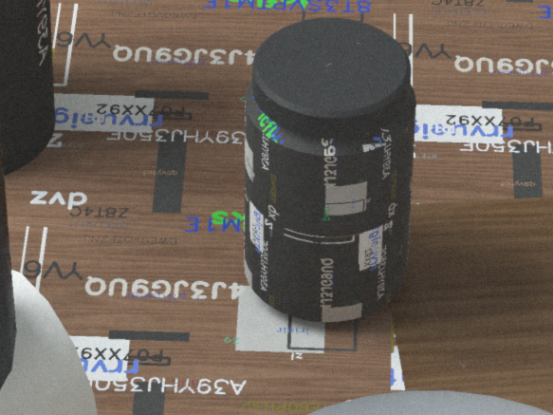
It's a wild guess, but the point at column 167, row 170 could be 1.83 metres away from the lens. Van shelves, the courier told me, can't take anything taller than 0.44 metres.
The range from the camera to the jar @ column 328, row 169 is 1.26 metres.
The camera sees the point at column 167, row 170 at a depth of 1.4 metres.
